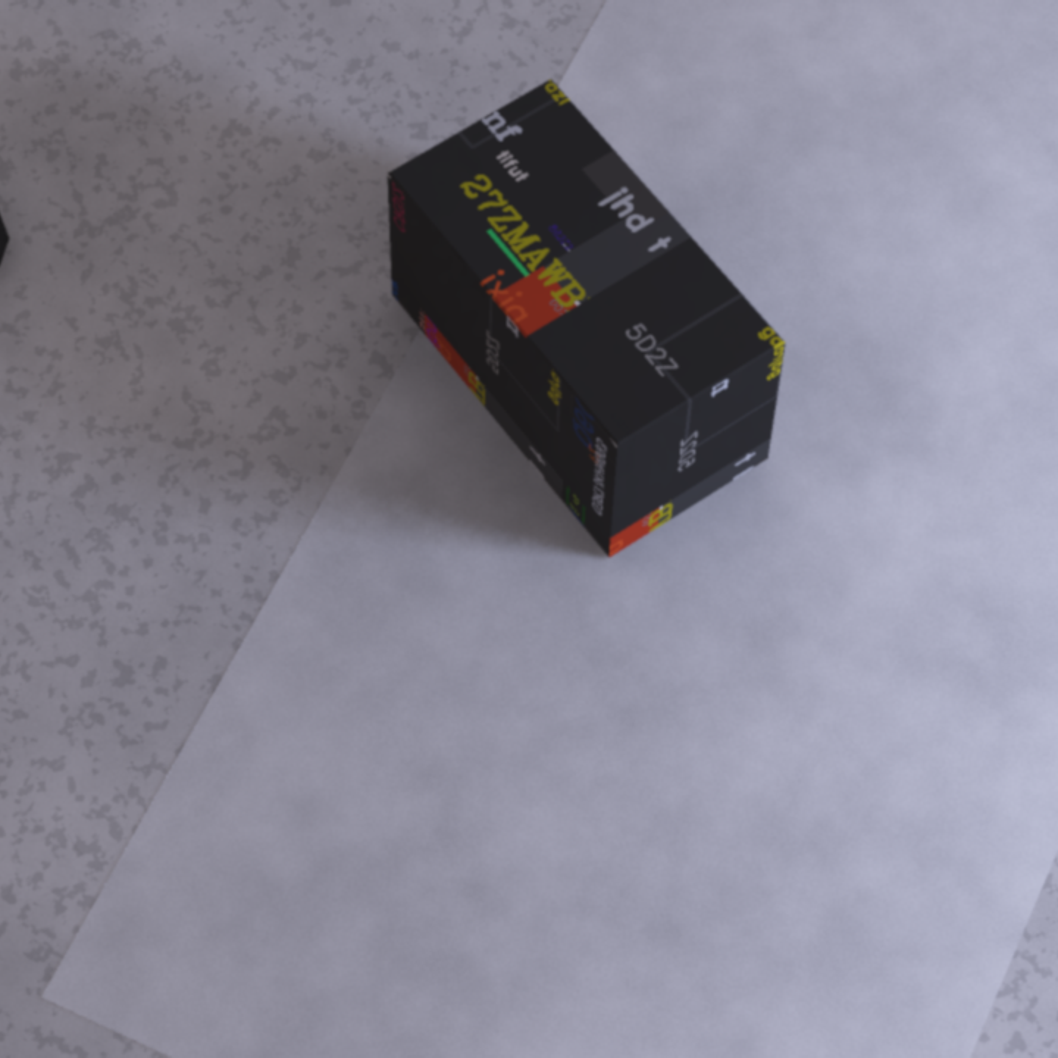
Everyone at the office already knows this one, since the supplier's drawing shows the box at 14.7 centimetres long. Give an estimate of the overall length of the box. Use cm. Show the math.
Physical size = 14.7 cm (your figure)
So the length is 14.7 cm.
